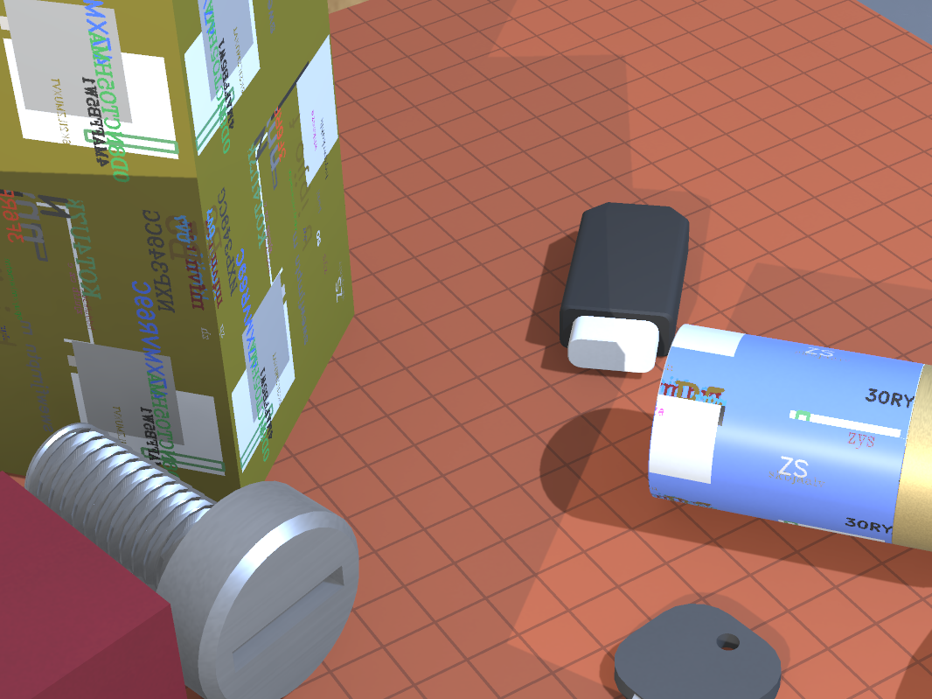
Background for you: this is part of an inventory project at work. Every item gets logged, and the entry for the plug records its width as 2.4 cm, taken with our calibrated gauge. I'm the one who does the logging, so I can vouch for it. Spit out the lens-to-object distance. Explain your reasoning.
Physical size = 2.4 cm (as stated)
Edge pixels: (567, 277), (680, 296)
Apparent size = √((680 − 567)² + (296 − 277)²) = 115 px
Focal length ≈ 2030 px
Depth = focal length × physical size / apparent size = 2030 × 2.4 / 115 = 42.4 cm
